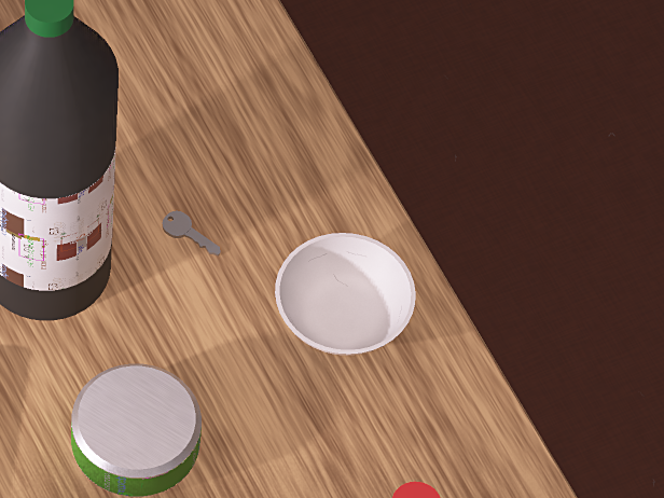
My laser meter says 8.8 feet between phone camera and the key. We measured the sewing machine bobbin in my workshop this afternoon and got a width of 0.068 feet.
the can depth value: 8.4 feet.
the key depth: 8.8 feet.
